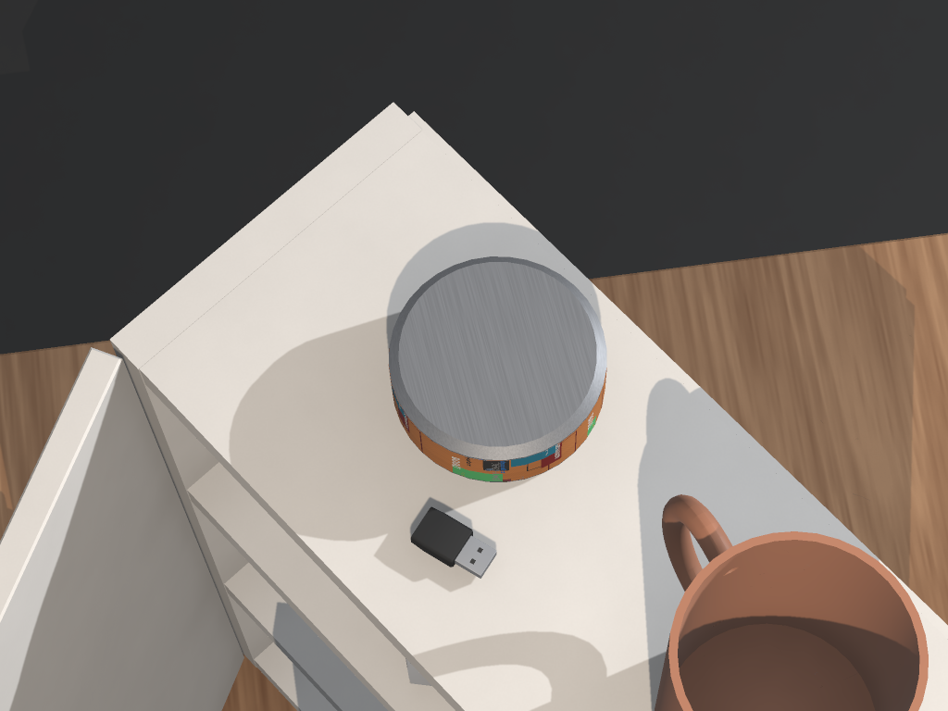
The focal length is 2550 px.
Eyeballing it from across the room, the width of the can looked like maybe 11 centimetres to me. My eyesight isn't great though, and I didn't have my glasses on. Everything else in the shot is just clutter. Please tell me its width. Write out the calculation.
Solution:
Distance ≈ 98.7 cm
Edge pixels: (389, 369), (606, 369)
Apparent span = 606 − 389 = 217 px
Physical span = distance × apparent span / focal length = 98.7 × 217 / 2550 = 8.4 cm
